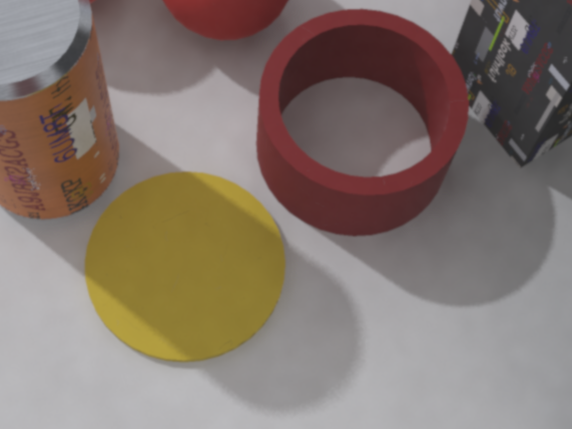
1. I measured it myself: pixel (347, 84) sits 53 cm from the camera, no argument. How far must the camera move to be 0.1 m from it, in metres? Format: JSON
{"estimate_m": 0.43}
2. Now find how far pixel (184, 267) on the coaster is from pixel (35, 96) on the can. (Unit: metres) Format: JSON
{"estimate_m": 0.124}
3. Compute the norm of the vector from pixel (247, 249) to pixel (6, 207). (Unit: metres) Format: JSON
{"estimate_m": 0.111}
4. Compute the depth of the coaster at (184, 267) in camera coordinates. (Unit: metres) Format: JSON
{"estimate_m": 0.485}
